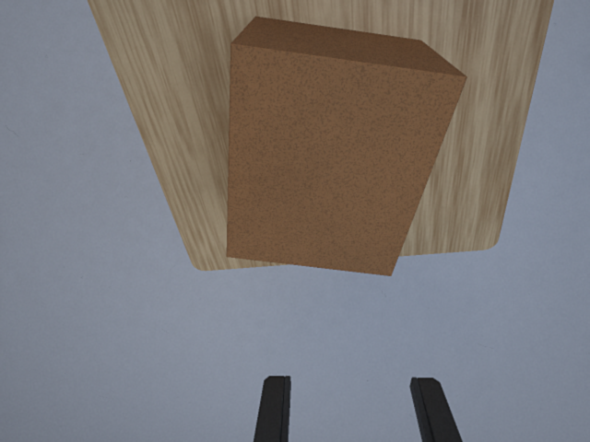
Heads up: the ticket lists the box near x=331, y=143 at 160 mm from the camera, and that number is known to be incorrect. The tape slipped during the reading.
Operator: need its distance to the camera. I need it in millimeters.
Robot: 199
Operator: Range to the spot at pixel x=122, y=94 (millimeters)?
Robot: 284
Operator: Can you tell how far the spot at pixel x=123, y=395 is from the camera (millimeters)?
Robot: 543
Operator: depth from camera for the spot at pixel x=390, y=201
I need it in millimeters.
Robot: 219
